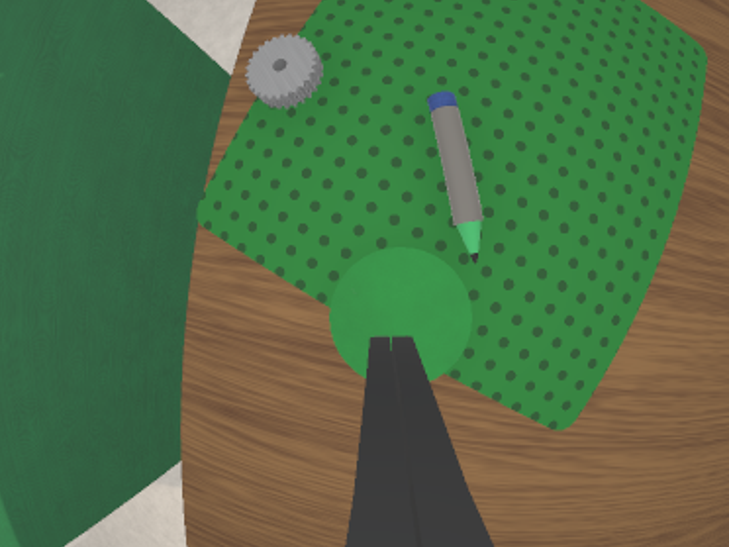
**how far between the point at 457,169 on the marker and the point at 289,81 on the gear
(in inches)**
5 inches

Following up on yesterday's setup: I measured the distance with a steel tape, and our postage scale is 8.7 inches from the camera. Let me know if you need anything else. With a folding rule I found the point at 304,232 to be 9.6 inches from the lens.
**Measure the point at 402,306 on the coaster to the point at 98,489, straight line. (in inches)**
28.9 inches

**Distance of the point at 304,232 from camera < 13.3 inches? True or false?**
True

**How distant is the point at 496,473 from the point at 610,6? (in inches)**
15.1 inches

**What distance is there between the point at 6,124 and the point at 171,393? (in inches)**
26.4 inches

